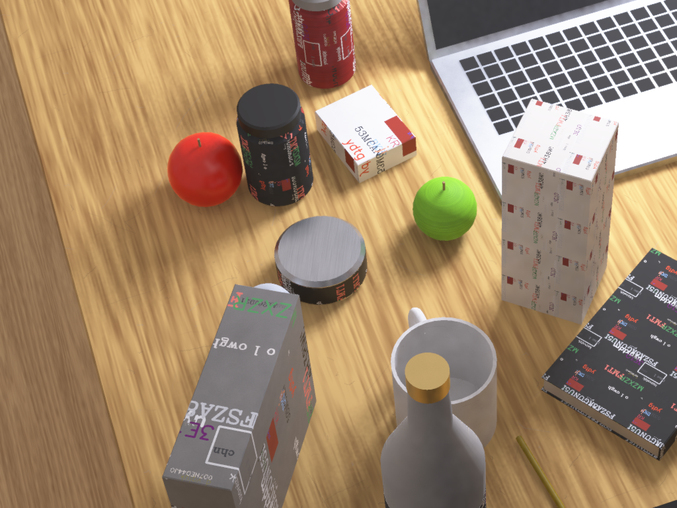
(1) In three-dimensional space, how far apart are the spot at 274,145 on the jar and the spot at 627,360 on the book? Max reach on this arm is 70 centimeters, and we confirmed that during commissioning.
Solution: 37.8 centimeters
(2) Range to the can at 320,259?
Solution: 148.3 centimeters
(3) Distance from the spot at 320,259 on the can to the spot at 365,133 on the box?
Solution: 16.5 centimeters
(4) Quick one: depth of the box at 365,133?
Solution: 158.5 centimeters
